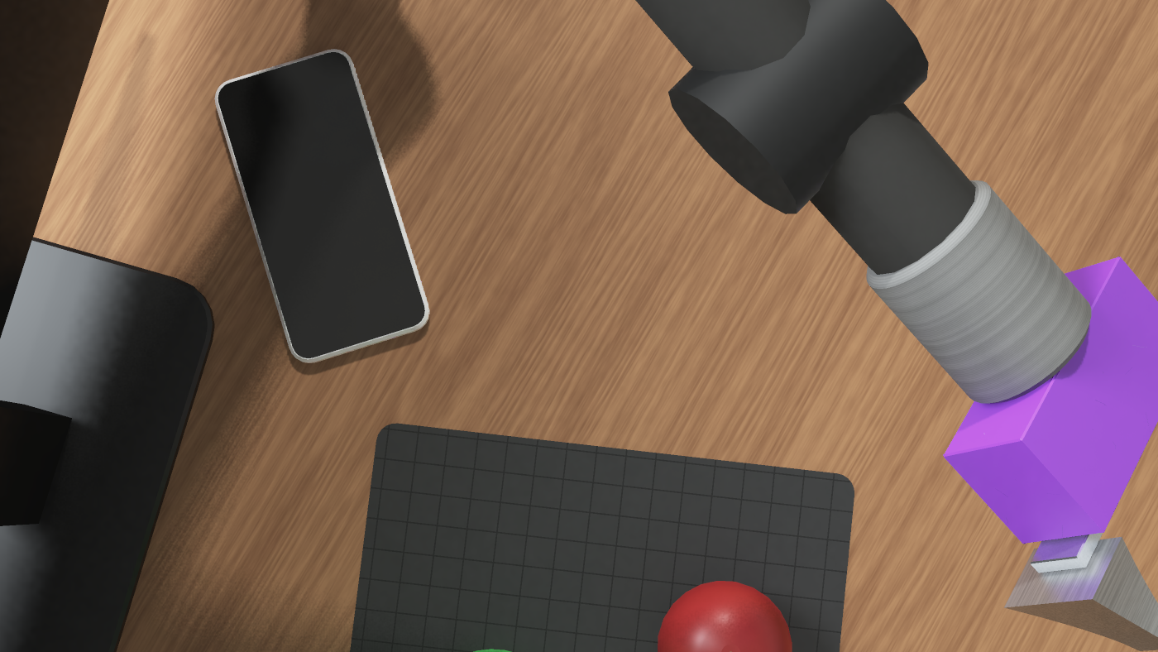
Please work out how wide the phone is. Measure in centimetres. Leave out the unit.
7.4
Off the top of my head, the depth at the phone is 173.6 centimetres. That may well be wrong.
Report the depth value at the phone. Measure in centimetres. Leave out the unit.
87.1
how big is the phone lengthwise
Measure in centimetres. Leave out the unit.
15.2
